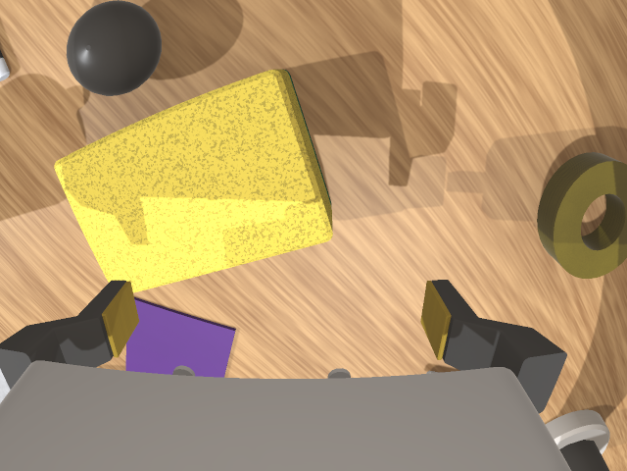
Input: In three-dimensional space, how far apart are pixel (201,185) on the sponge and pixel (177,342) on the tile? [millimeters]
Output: 122 mm
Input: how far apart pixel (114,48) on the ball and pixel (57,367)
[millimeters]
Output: 118 mm
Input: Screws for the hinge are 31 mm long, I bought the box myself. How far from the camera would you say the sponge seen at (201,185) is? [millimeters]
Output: 154 mm
